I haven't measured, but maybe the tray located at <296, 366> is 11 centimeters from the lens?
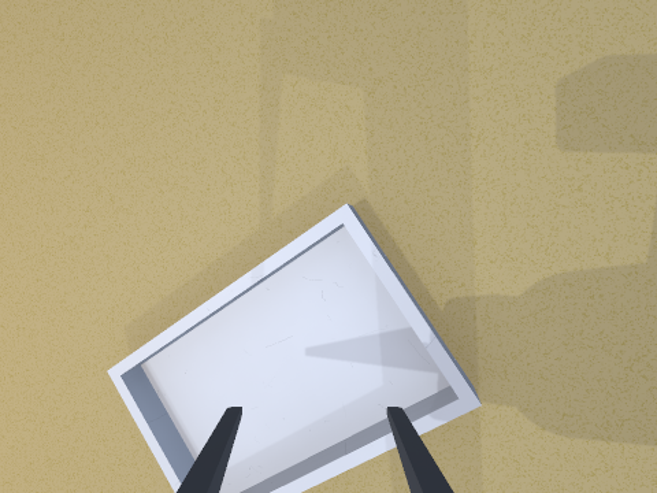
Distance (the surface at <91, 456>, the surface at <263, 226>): 21.9 centimeters.
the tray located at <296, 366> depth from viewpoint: 21.7 centimeters.
